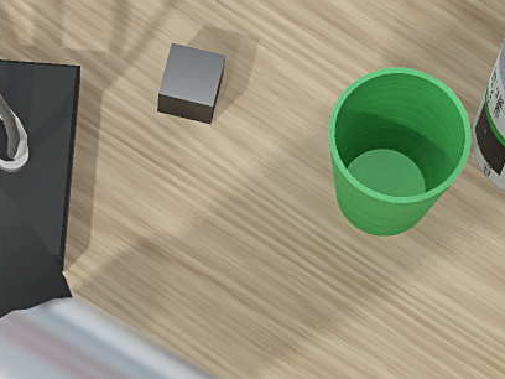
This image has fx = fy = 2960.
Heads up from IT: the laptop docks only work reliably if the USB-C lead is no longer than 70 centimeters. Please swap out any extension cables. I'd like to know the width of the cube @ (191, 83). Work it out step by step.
Distance from the camera ≈ 154.6 cm
Edge pixels: (164, 76), (218, 90)
Size in the image = √((218 - 164)² + (90 - 76)²) = 56 px
Real size = distance from the camera × size in the image / focal length = 154.6 × 56 / 2960 = 2.9 cm
